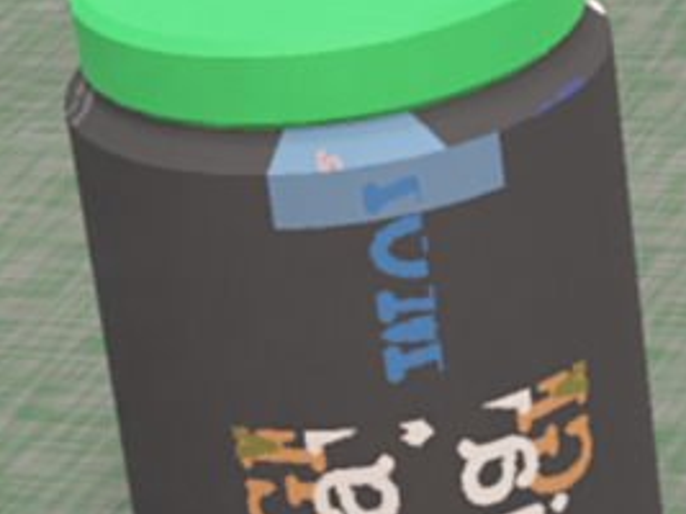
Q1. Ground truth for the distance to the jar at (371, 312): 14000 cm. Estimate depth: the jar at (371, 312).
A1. About 62.4 cm, going by the photo. Is 14000 cm a typo?

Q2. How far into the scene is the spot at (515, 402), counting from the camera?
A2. 63.8 cm

